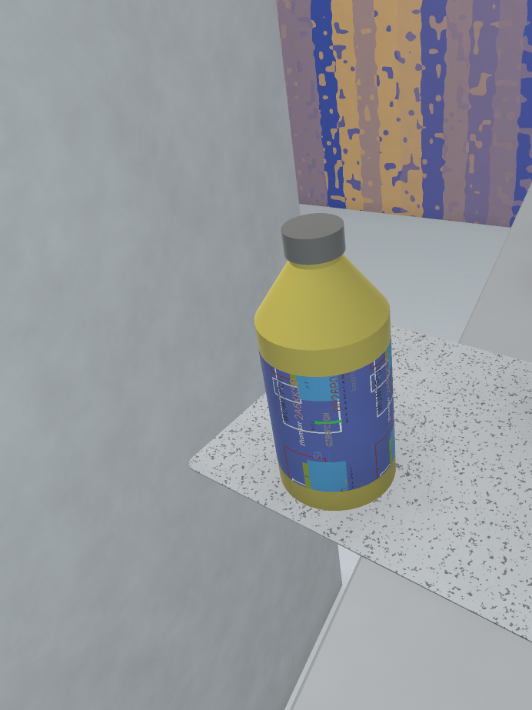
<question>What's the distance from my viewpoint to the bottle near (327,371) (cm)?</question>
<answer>Around 31.3 cm</answer>
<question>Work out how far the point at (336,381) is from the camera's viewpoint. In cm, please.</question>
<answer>Around 31.7 cm</answer>
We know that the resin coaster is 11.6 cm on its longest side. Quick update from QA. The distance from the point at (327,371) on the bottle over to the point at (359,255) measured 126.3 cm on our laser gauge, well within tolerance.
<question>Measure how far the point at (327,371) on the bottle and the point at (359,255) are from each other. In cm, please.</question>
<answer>126.3 cm</answer>
